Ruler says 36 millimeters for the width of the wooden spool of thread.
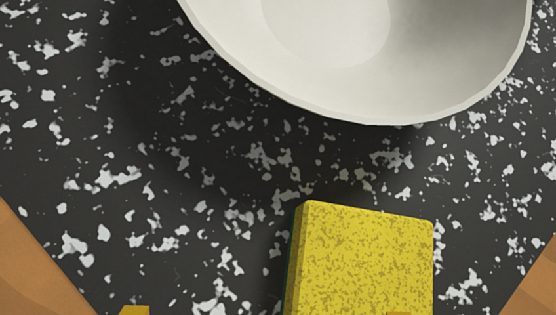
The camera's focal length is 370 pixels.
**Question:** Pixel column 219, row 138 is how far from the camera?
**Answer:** Estimated at 188 millimeters.

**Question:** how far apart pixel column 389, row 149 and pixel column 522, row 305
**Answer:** approx 107 millimeters

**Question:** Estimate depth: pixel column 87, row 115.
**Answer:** Estimated at 178 millimeters.

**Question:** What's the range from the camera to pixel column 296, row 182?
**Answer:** Roughly 189 millimeters from the viewpoint.

